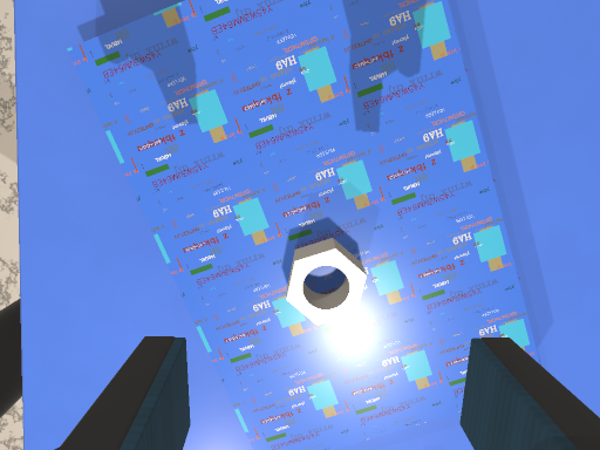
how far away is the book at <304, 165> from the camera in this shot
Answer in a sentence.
The range from the camera to the book at <304, 165> is 18.8 cm.
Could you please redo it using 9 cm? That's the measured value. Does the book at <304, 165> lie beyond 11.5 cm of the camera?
no
